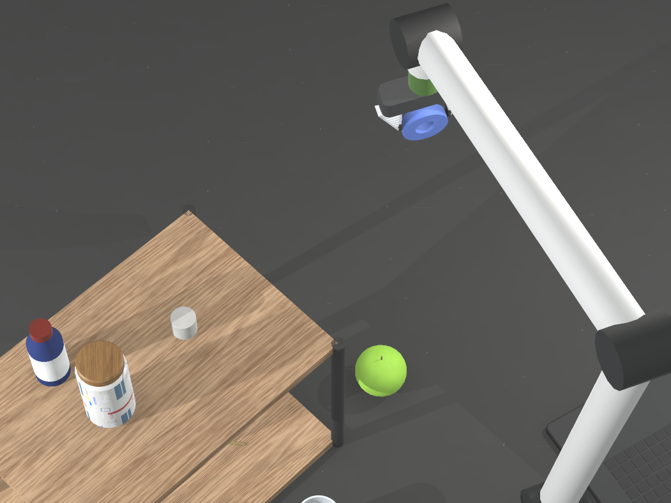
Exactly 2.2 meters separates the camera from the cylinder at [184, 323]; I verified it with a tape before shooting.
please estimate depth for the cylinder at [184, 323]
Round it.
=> 2.2 meters
